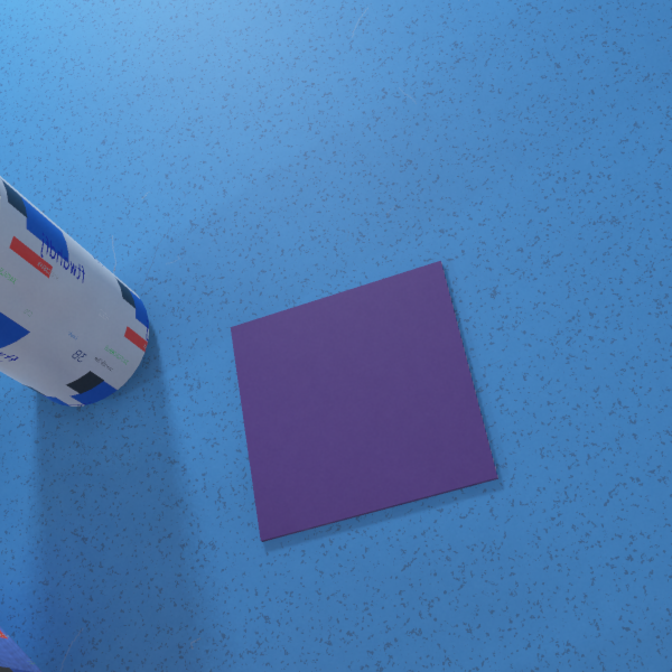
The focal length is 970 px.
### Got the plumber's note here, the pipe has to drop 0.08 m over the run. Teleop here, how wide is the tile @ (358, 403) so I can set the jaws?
0.1 m

